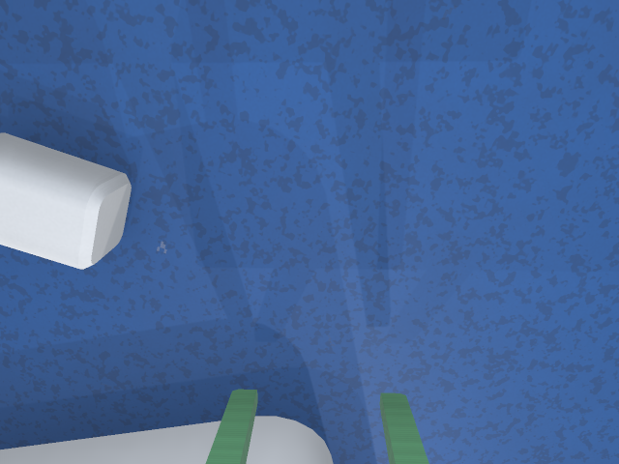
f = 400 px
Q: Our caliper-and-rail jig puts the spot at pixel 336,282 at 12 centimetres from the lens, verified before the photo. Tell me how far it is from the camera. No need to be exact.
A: 12 centimetres.
